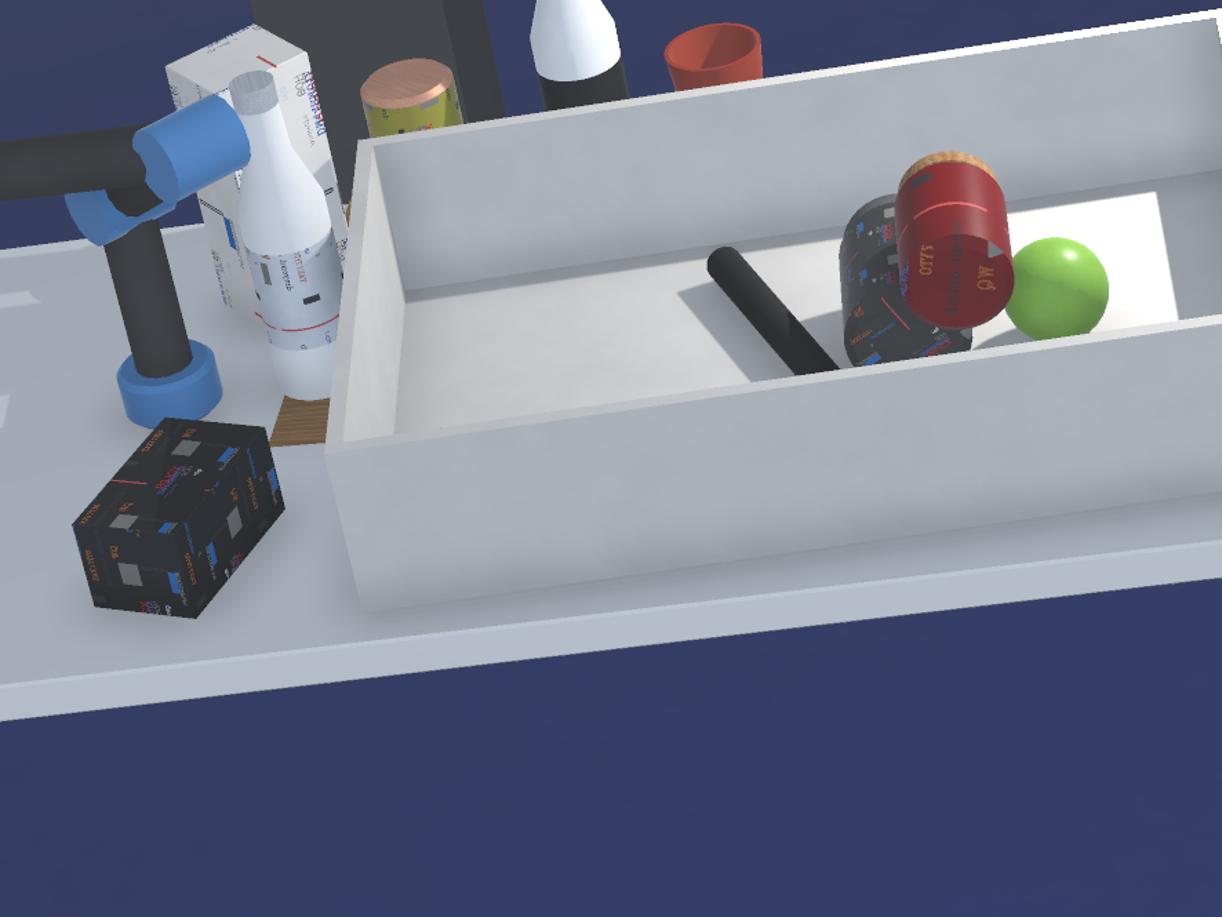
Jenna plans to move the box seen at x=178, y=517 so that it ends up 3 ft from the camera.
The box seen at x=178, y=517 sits 10 ft from the camera.
